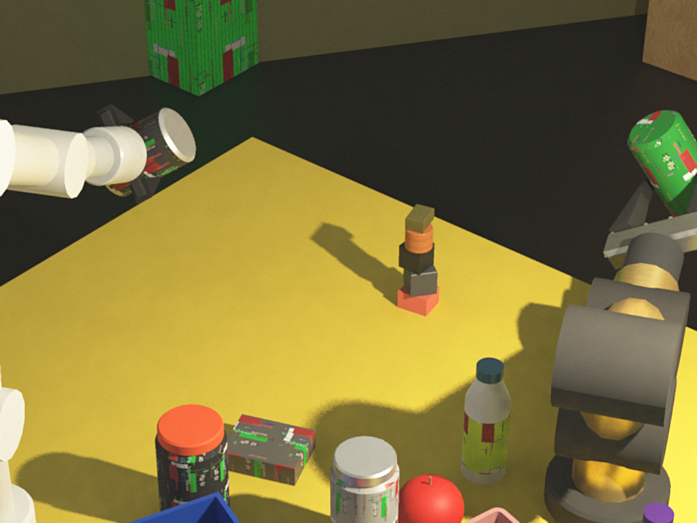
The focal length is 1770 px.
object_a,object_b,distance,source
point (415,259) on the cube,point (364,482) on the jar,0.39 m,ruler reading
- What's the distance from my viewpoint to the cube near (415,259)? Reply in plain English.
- 1.82 m.
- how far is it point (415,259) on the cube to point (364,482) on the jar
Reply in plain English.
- Based on your figure, 0.39 m.
